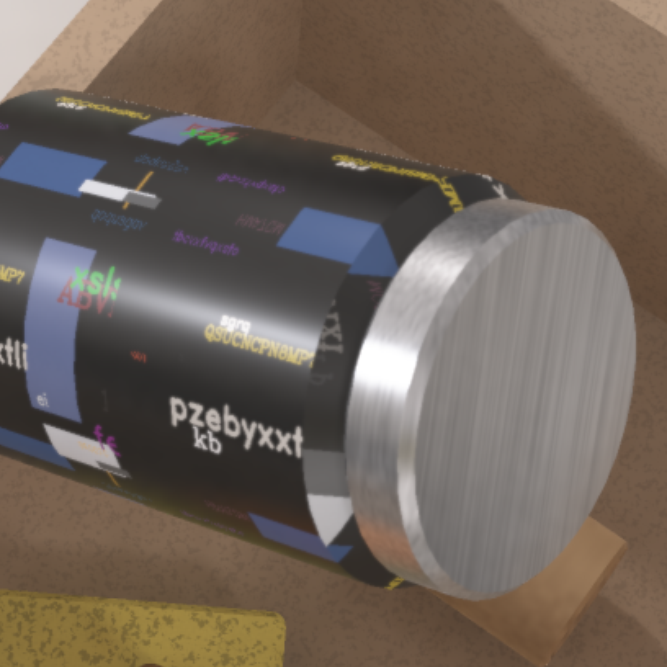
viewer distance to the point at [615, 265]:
43 cm
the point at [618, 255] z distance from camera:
60 cm
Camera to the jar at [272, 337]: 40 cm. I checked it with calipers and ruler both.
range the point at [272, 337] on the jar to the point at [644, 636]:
21 cm
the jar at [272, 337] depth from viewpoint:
40 cm
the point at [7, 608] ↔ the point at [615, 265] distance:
18 cm
